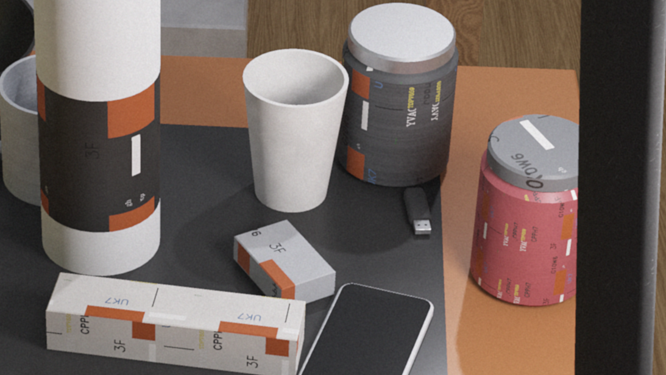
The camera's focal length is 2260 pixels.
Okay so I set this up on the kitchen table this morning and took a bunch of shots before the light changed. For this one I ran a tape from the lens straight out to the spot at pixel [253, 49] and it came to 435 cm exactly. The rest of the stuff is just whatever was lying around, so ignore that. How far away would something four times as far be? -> That comes to 1740 cm.
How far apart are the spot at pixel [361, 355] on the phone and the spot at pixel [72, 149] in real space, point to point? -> 30 cm
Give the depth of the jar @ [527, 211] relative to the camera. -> The camera is 194 cm from the jar @ [527, 211].
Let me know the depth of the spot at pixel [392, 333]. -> The depth is 195 cm.
